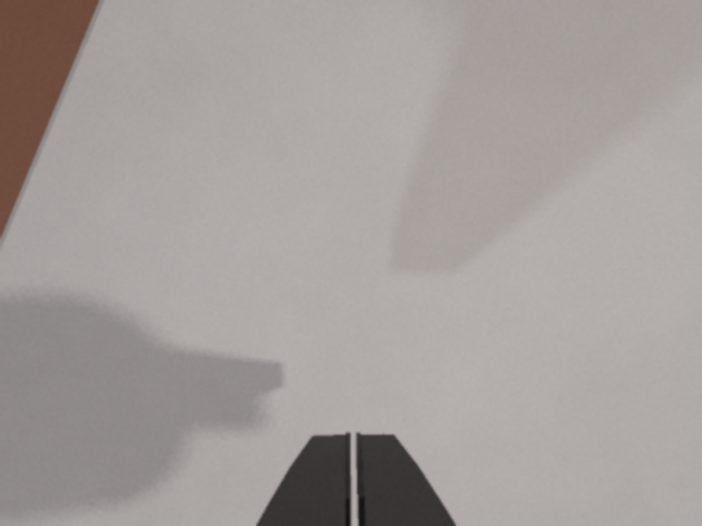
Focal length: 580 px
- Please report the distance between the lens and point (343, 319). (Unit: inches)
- 6 inches
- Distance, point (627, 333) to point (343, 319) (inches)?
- 2.9 inches
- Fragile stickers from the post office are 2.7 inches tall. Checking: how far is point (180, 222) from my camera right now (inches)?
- 5.8 inches
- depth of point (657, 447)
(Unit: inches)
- 6.3 inches
